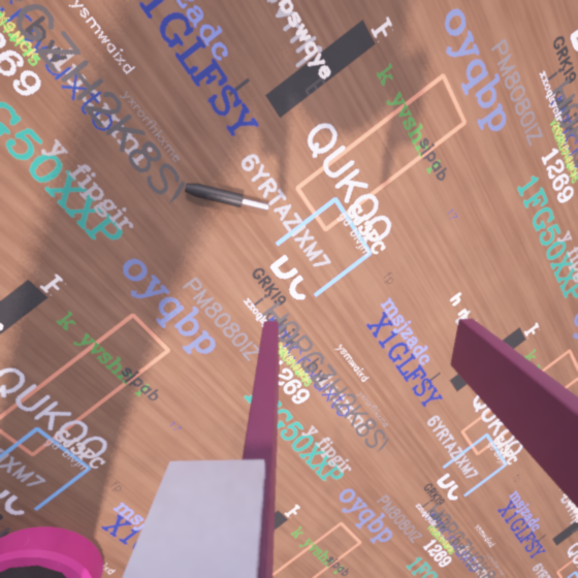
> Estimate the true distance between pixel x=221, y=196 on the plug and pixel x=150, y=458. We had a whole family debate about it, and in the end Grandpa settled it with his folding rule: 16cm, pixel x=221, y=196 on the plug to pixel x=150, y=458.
Straight line: 16cm.
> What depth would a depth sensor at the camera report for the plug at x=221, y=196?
15.4cm.
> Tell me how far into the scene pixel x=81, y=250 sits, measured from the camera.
That's 15.5cm.
